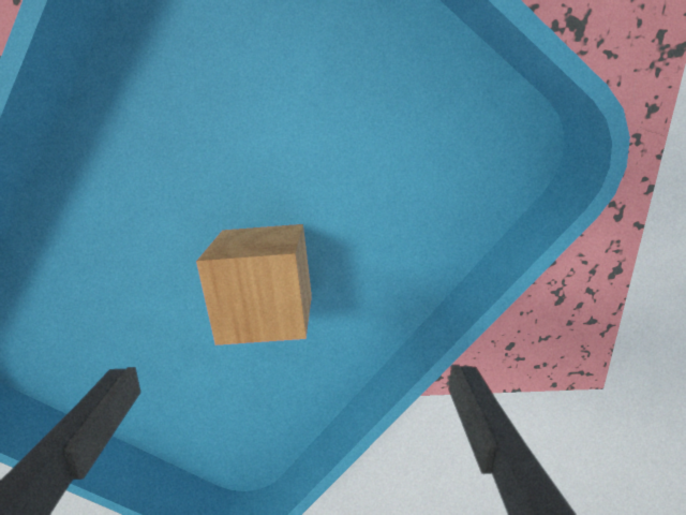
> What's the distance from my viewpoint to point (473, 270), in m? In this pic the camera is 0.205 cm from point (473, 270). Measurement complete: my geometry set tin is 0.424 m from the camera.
About 0.205 m, going by the photo. Is 0.205 cm a typo?
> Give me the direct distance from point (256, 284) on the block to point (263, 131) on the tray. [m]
About 0.069 m
